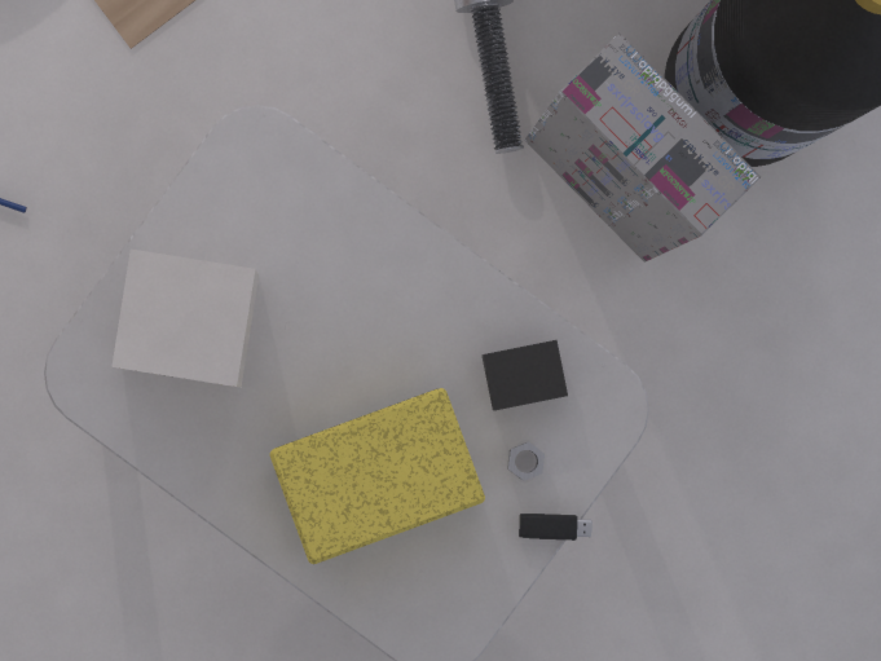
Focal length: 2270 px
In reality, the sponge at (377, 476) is 2.2 in wide.
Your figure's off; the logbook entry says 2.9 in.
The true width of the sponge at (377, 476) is 2.9 in.
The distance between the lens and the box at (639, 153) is 52.8 in.
